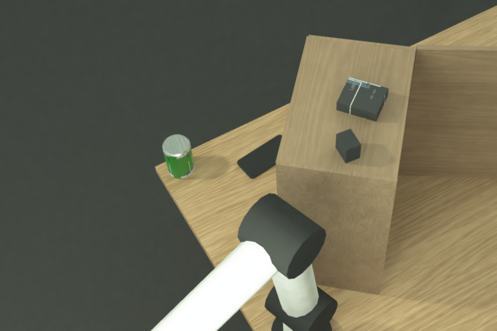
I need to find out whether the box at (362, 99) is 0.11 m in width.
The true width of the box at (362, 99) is 0.09 m.
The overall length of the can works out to 0.12 m.
